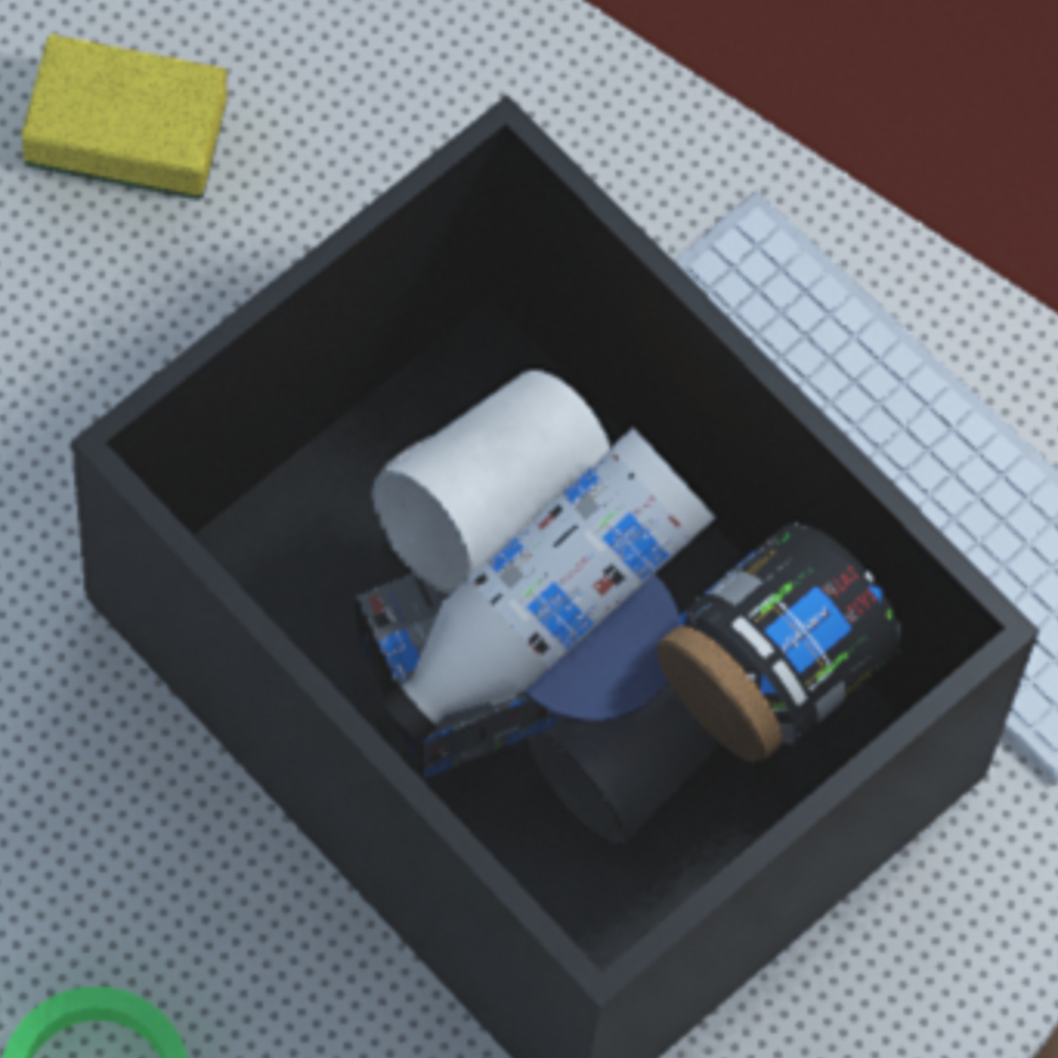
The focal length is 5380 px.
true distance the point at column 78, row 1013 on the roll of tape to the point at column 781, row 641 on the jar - 0.4m
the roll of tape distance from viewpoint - 2.8m
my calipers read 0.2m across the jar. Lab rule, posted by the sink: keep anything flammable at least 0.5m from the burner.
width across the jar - 0.2m
